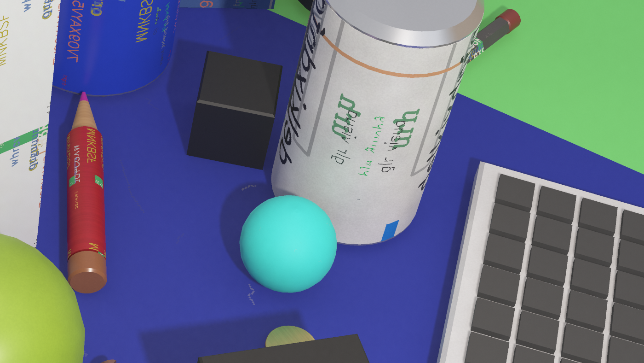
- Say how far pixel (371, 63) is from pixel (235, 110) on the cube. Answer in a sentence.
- A straight line from pixel (235, 110) on the cube to pixel (371, 63) would be 3.7 in long.
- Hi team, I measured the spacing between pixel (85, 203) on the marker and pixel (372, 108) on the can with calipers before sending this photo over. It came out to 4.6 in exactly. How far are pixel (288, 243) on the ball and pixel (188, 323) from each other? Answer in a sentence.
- Taking depth into account, pixel (288, 243) on the ball and pixel (188, 323) are 1.9 in apart.
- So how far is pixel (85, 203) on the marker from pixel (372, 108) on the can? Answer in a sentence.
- Between pixel (85, 203) on the marker and pixel (372, 108) on the can, the distance is 4.6 in.
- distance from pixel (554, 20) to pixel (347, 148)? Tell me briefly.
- As the crow flies, pixel (554, 20) to pixel (347, 148) is 8.2 in.
